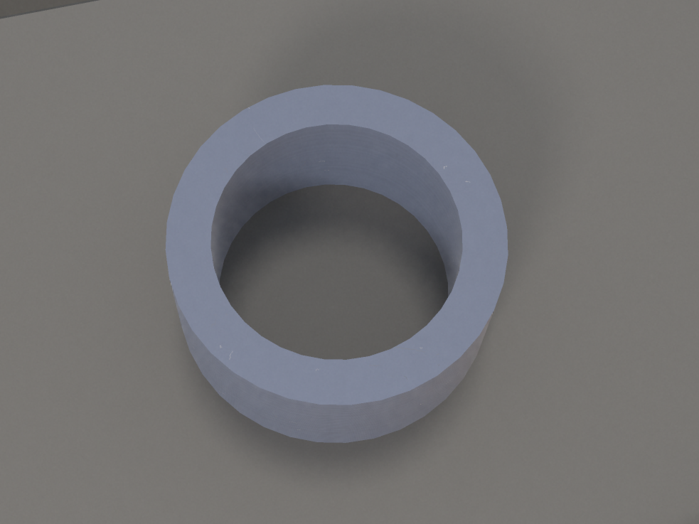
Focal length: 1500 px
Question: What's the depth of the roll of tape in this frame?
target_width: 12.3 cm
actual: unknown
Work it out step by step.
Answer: Physical span: about 10.2 cm
Edge pixels: (172, 202), (489, 320)
Span in pixels = sqrt((489 - 172)^2 + (320 - 202)^2) = 338 px
Distance from the camera = focal length * physical span / span in pixels = 1500 * 10.2 / 338 = 45.3 cm
